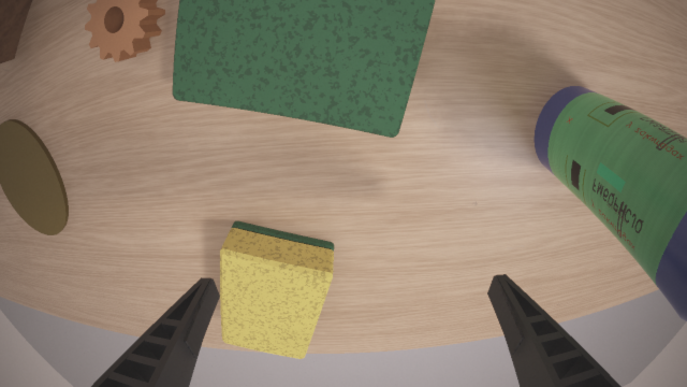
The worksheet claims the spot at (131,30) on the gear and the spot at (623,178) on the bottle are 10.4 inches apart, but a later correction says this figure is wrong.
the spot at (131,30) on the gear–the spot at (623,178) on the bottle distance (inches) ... 8.4
